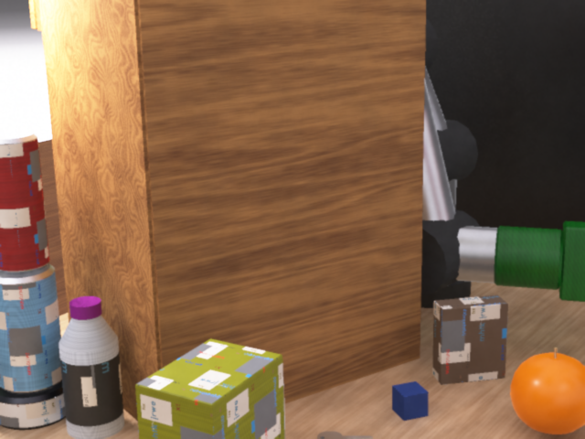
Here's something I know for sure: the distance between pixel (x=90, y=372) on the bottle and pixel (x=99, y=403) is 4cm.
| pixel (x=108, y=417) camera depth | 109cm. |
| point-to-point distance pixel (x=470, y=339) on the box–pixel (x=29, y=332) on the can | 54cm. |
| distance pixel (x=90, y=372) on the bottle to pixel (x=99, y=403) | 4cm. |
